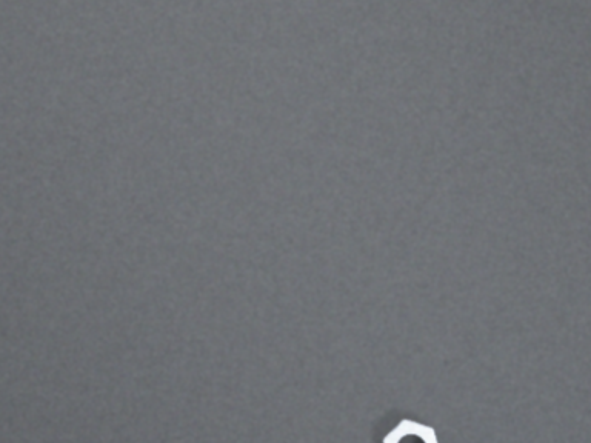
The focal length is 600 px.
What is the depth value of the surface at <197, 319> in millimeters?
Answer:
Roughly 440 millimetres.
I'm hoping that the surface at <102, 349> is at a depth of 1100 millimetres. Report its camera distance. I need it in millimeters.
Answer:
I'd estimate 446 millimetres.
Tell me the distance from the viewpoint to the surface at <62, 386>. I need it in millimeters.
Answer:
The surface at <62, 386> sits about 443 millimetres away.
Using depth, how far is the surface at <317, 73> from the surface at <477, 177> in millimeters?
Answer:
Straight line: 148 millimetres.
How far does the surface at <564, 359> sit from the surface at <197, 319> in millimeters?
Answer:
approx 253 millimetres
